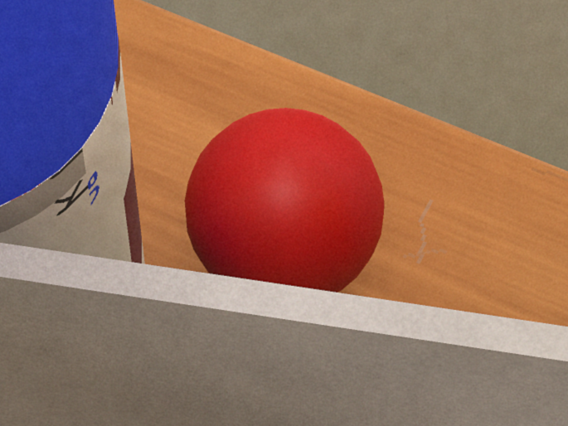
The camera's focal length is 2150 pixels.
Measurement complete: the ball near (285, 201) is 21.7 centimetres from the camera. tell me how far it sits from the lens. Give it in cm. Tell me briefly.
The depth is 21.7cm.

